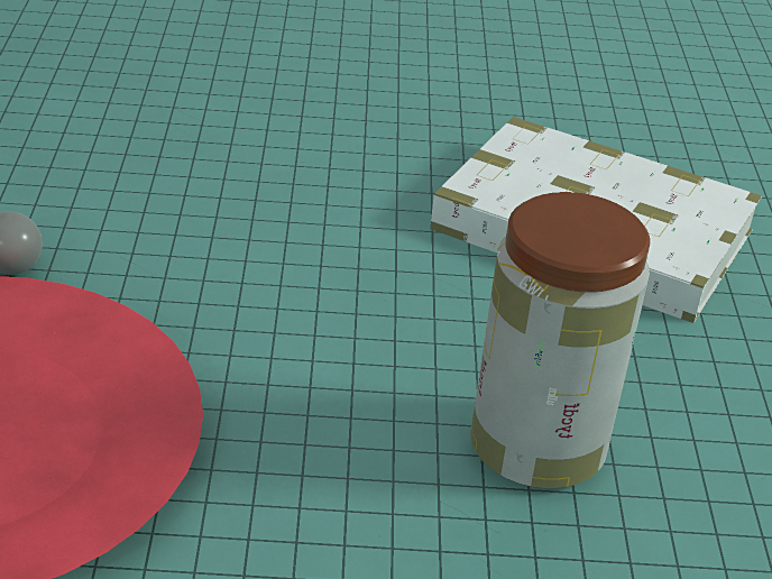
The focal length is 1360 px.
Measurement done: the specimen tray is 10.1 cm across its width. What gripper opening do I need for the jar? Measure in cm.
7.4

